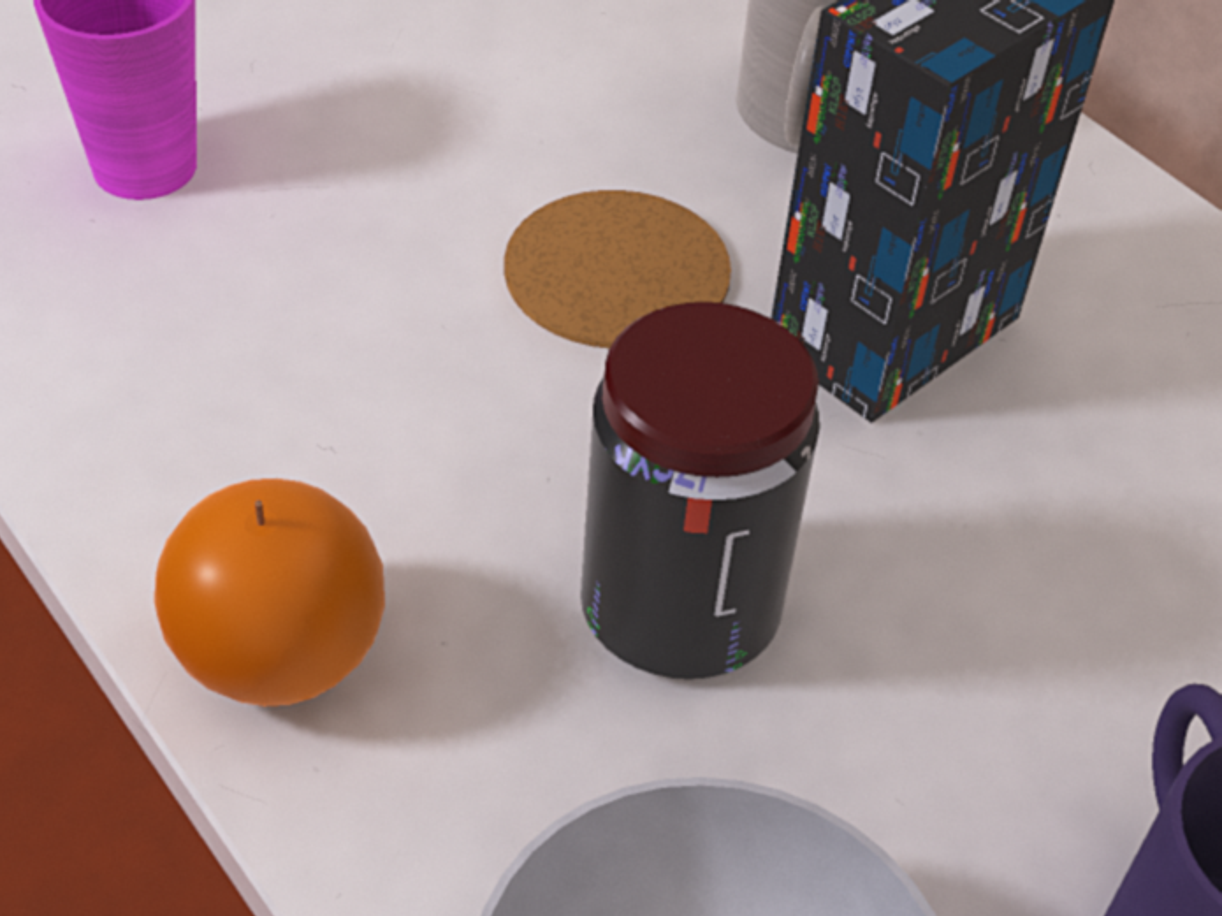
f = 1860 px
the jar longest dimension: 0.135 meters
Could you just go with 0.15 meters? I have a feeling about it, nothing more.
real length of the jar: 0.135 meters
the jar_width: 0.072 meters
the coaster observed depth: 0.812 meters
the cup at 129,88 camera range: 0.786 meters
